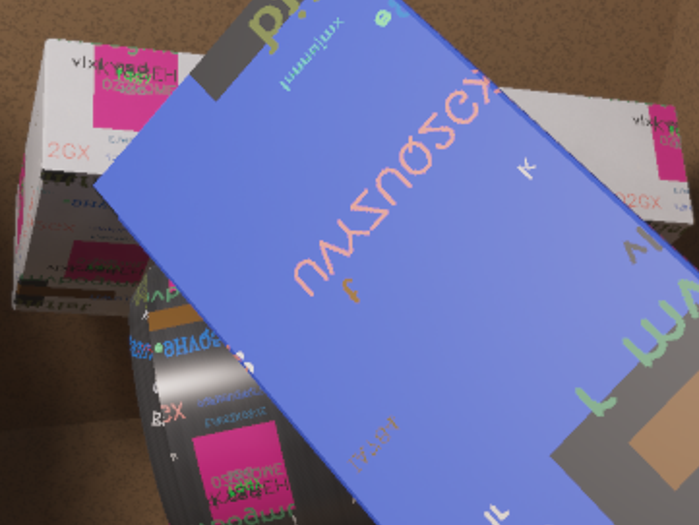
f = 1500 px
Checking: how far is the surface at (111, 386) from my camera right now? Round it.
0.55 m.

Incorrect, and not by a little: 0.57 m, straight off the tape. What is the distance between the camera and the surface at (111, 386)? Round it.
0.57 m.

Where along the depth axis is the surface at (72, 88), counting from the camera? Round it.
0.39 m.

